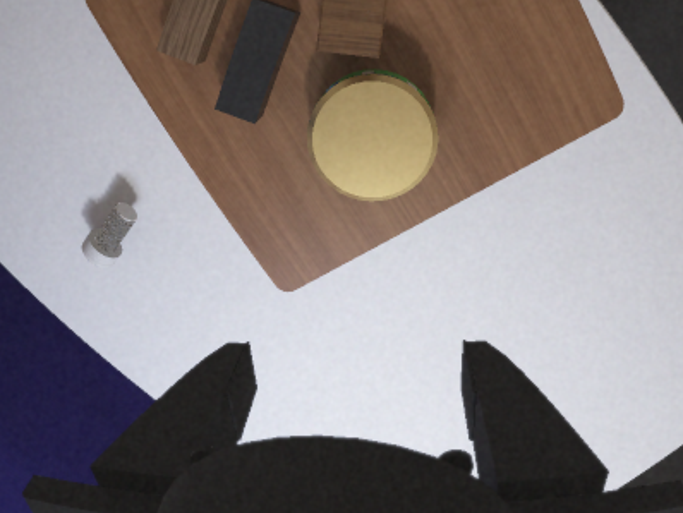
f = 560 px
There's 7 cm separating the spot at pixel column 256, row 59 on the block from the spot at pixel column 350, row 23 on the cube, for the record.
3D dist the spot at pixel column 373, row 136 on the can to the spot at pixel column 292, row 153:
7 cm
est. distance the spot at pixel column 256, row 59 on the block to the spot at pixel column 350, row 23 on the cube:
7 cm
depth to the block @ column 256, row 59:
36 cm
